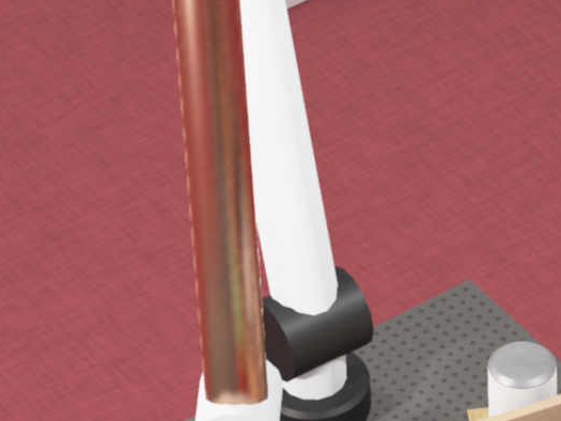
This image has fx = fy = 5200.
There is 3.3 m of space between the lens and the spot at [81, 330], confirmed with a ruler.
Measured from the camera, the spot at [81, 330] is 3.3 m away.
